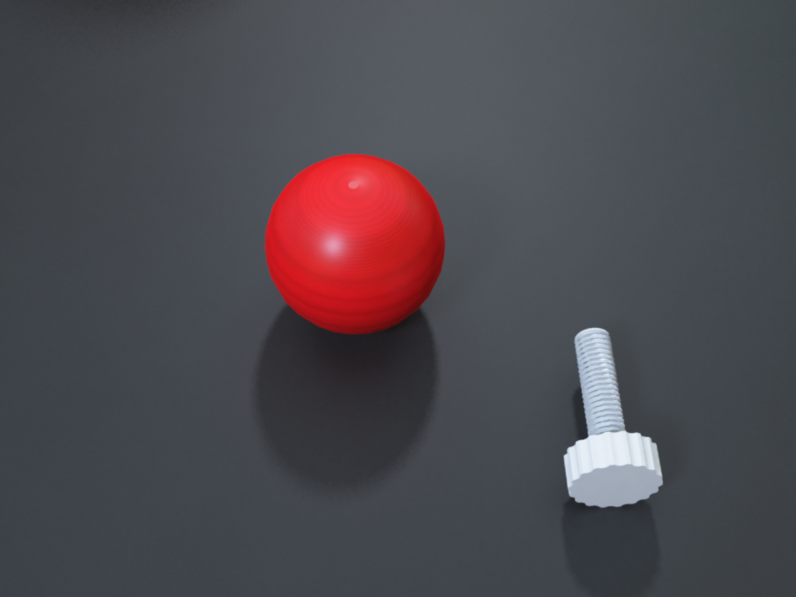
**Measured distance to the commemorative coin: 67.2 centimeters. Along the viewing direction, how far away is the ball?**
24.9 centimeters.

